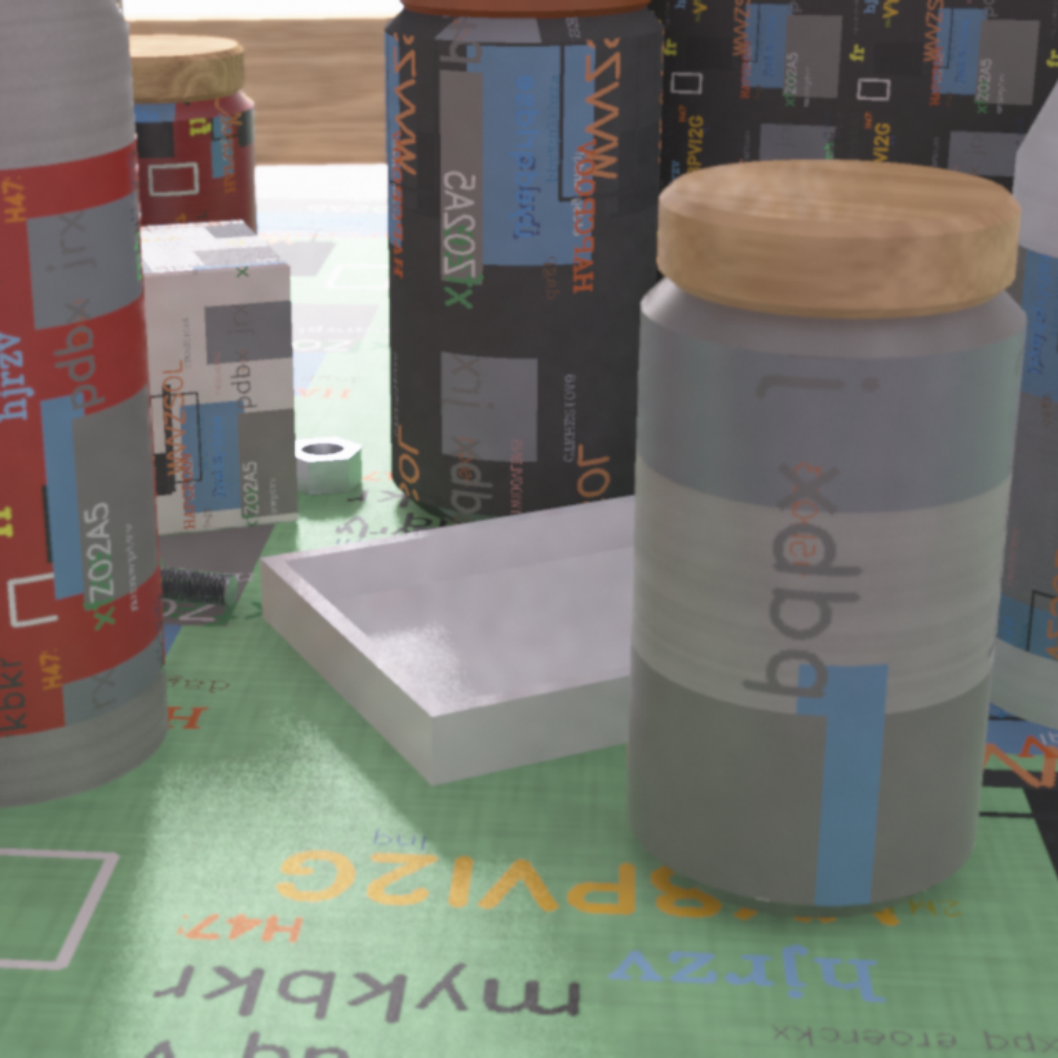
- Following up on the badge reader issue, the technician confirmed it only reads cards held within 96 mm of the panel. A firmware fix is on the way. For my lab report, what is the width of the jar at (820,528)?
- 61 mm.
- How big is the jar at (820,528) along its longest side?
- 130 mm.
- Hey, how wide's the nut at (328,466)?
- 18 mm.
